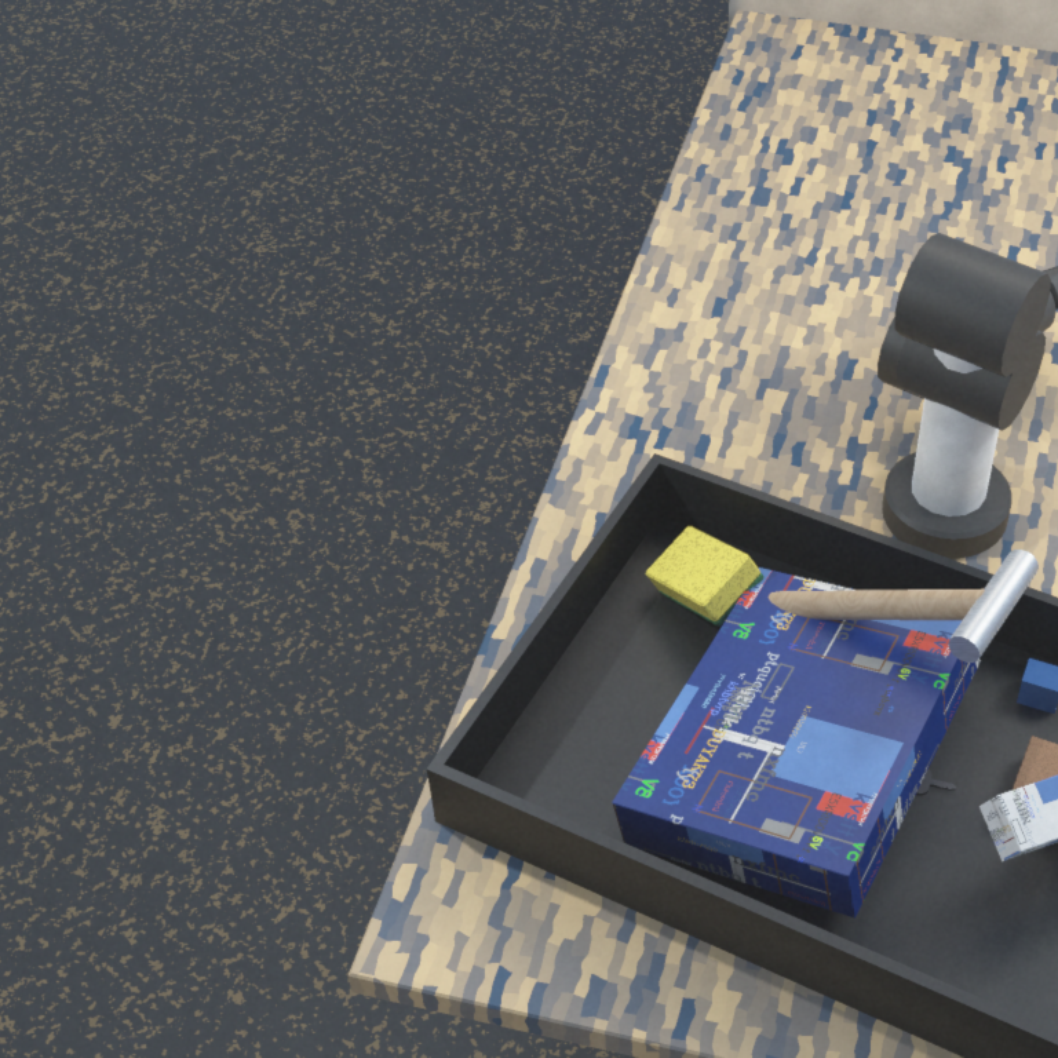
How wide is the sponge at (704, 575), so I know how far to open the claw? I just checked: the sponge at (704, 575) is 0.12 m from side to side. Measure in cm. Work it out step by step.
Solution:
True size ~ 12.0 cm (as stated)
No estimate is needed, so the answer is 12.0 cm.
